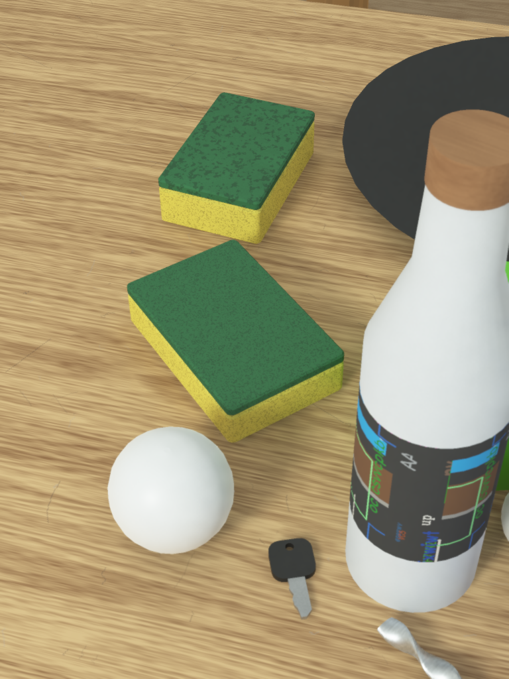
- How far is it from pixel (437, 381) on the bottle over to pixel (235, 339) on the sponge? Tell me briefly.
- About 0.197 m, straight-line.
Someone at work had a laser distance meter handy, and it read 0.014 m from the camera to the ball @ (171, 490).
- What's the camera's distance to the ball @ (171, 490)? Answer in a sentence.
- About 0.472 m, going by the photo. Is 0.014 m a typo?
